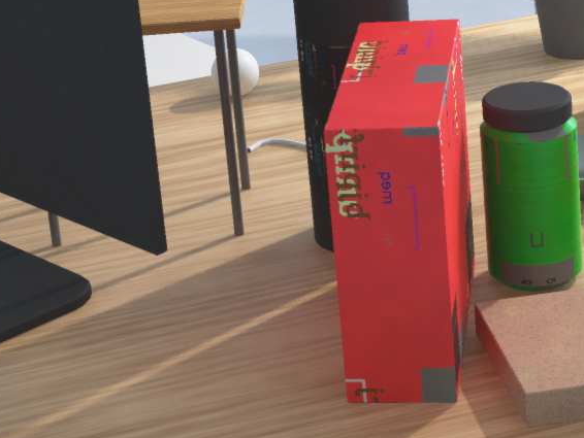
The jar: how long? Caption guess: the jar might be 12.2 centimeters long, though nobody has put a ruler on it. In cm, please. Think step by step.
Depth ≈ 133.9 cm
Opposite edges: (526, 81), (535, 289)
Span in pixels = √((535 - 526)² + (289 - 81)²) = 208 px
Focal length ≈ 2110 px
True span = depth × span in pixels / focal length = 133.9 × 208 / 2110 = 13.2 cm
